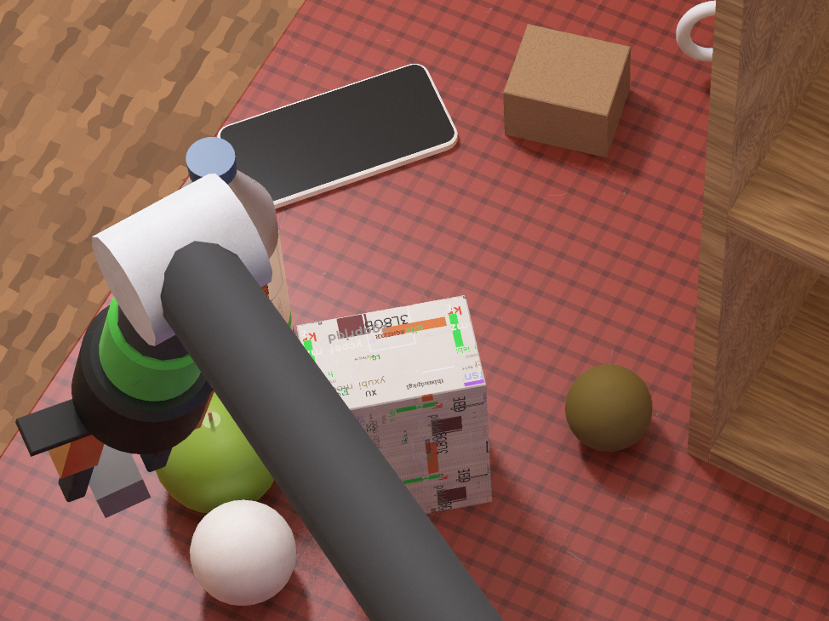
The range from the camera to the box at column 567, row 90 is 2.1 m.
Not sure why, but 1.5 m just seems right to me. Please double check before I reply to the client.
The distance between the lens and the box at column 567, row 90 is 2.1 m.
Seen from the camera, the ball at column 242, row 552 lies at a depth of 1.9 m.
